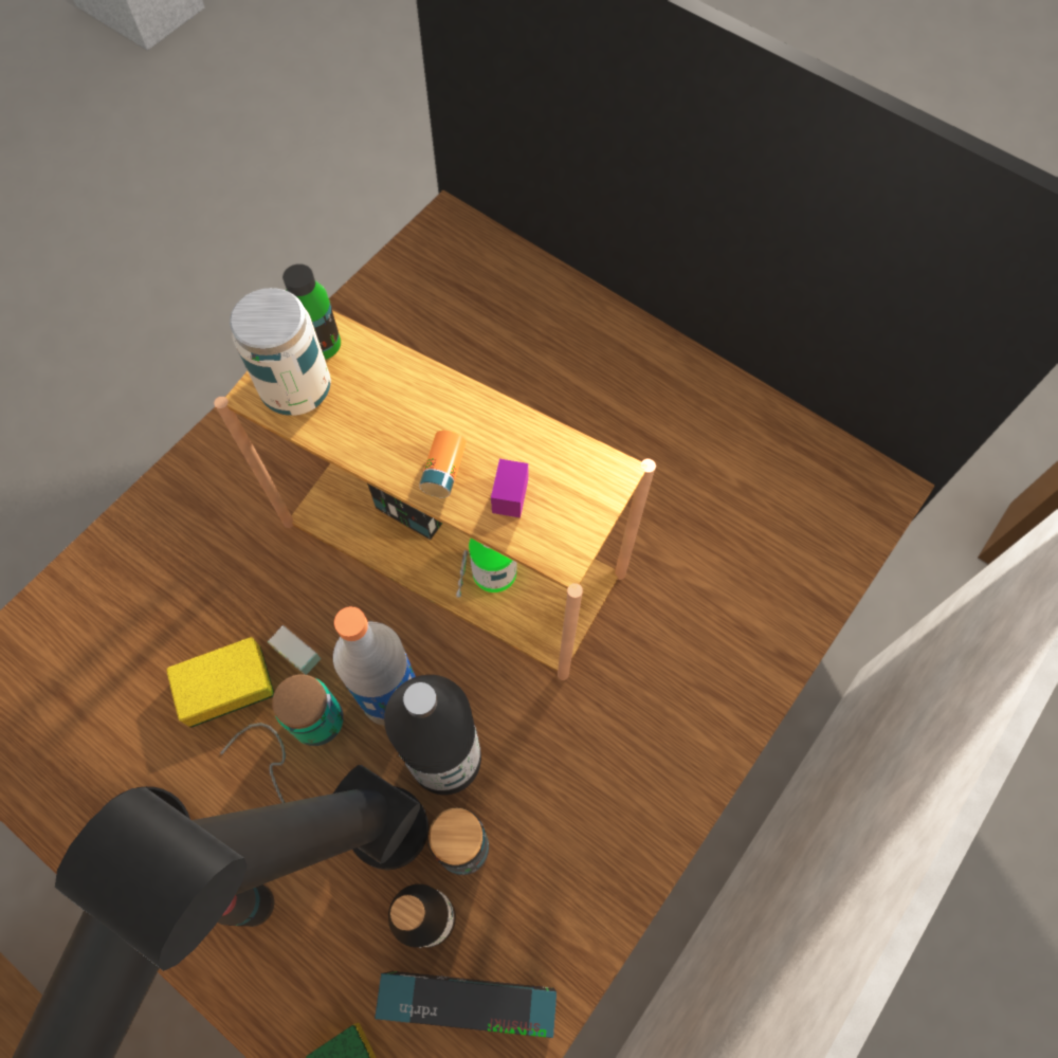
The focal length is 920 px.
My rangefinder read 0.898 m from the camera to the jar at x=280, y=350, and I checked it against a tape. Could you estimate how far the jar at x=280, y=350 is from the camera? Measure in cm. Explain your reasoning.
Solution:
Distance = 89.8 cm (as stated)
No estimate is needed, so the answer is 89.8 cm.
